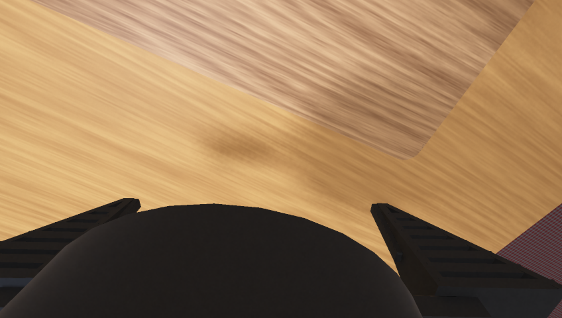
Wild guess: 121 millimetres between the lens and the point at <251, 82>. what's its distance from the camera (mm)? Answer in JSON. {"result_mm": 153}
